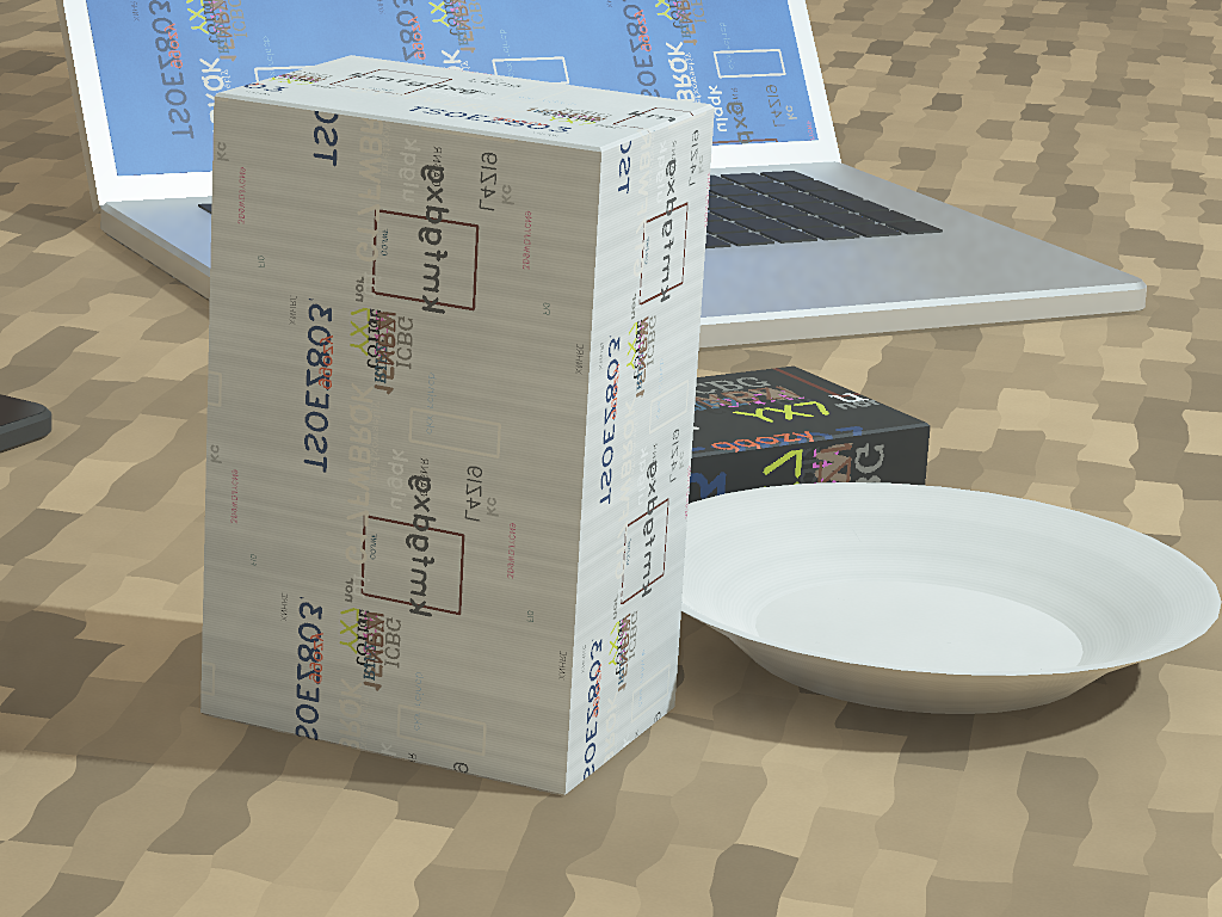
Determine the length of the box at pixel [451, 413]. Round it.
approx. 16cm
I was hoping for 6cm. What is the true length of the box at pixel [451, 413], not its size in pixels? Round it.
approx. 16cm
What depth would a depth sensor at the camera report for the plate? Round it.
approx. 87cm
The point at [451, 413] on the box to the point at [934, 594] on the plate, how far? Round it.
approx. 20cm
